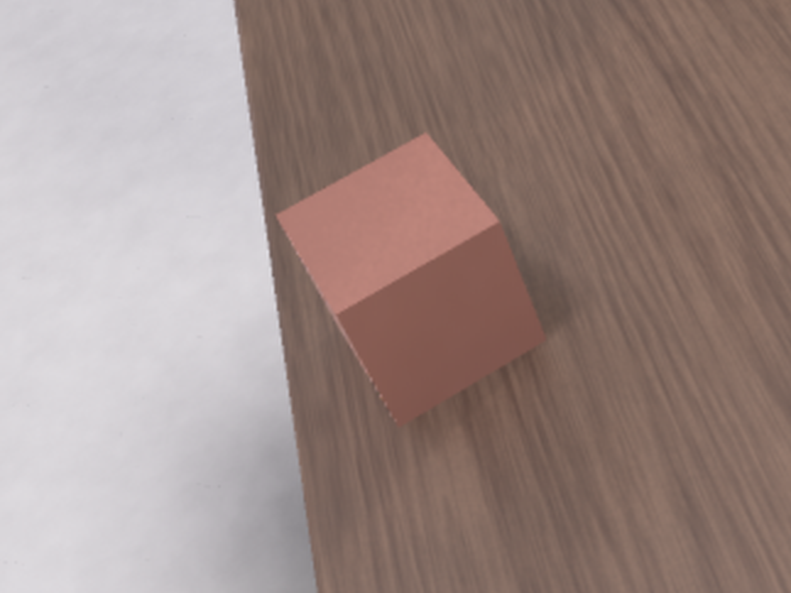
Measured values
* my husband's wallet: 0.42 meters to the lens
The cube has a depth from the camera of 0.241 meters.
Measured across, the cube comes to 0.035 meters.
